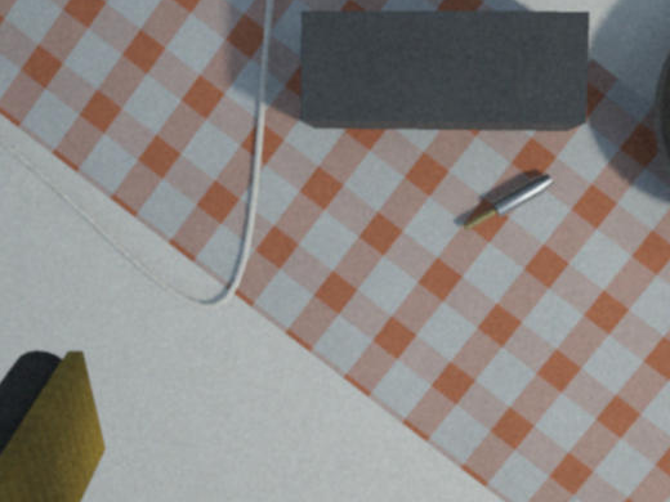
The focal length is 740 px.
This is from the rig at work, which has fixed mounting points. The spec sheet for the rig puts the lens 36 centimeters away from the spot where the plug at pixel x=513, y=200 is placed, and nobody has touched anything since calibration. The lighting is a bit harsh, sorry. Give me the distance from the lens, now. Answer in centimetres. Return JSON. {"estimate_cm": 36}
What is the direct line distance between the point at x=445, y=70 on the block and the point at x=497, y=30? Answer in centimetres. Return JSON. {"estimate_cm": 2.9}
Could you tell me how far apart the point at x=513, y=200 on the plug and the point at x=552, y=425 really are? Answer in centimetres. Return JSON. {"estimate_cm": 11.8}
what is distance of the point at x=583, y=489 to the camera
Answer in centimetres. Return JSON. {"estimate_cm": 37.6}
